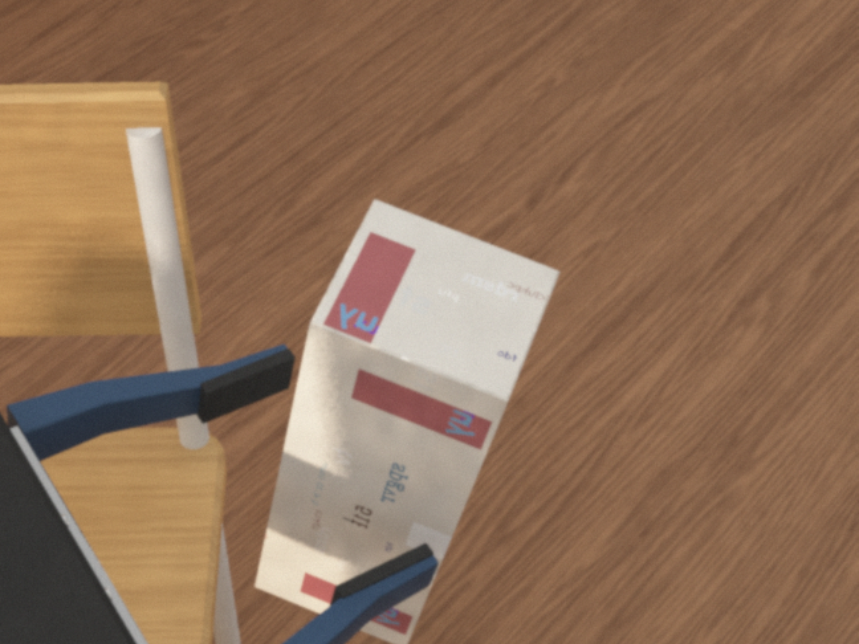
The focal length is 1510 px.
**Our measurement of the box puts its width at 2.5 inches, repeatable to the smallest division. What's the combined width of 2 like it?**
5 inches

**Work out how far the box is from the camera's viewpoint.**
18.5 inches

